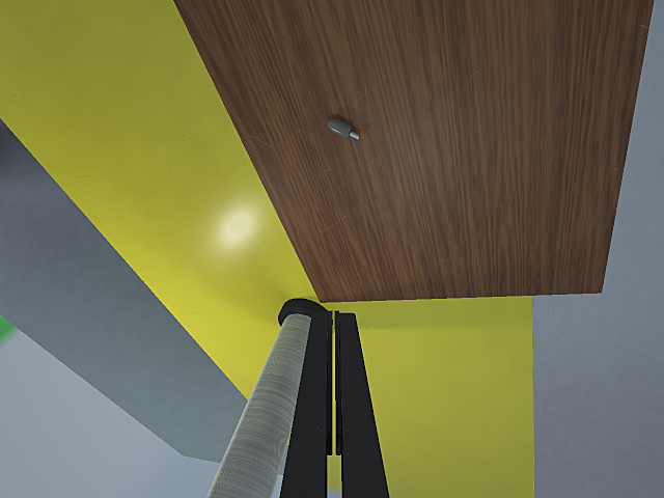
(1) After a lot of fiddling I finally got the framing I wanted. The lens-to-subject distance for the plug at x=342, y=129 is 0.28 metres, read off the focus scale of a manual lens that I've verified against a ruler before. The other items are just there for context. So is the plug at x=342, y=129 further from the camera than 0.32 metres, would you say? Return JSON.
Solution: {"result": false}
